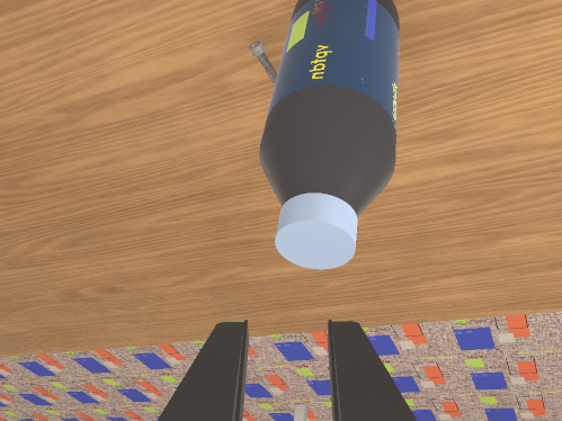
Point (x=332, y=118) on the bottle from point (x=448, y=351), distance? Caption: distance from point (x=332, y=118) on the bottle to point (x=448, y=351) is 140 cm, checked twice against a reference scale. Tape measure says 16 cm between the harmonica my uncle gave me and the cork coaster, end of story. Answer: 140 cm
